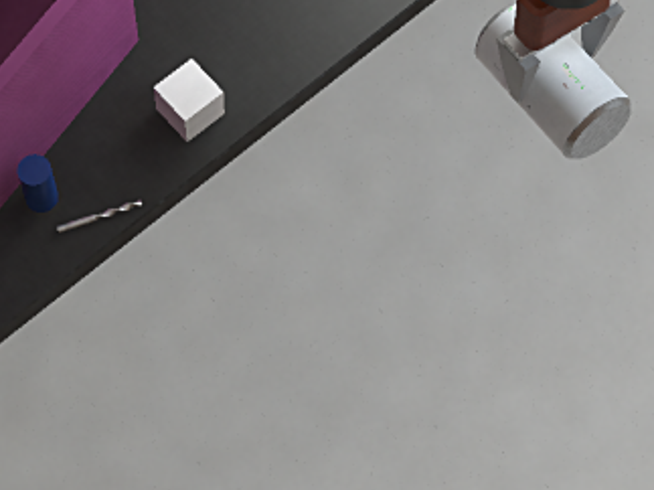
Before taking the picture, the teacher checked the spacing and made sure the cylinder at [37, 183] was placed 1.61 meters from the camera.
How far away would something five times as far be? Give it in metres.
8.05 meters
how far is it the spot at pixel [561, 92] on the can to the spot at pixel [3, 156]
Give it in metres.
0.47 meters
